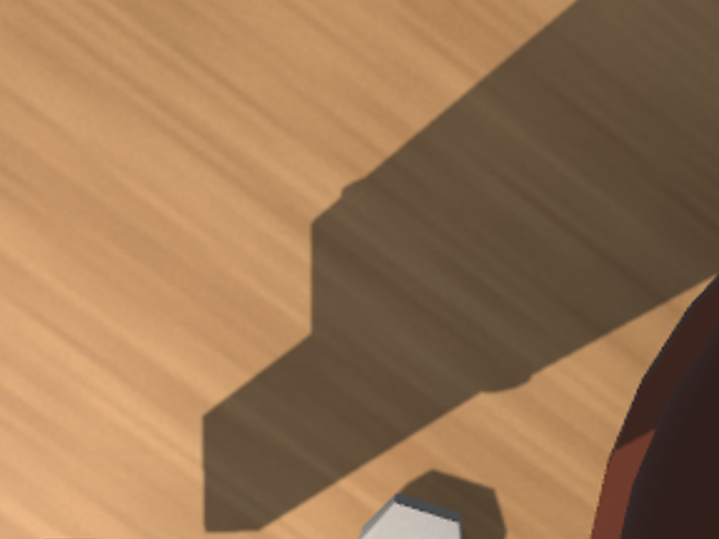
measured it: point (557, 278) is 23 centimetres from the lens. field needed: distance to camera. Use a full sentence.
The camera sees point (557, 278) at a depth of 23 centimetres.

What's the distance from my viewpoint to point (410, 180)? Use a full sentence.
The camera is separated from point (410, 180) by 23 centimetres.

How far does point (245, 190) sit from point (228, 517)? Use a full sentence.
In the real scene, point (228, 517) and point (245, 190) are separated by 5.9 centimetres, point to point.

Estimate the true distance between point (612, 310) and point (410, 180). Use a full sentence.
The straight-line distance between point (612, 310) and point (410, 180) is 4.3 centimetres.

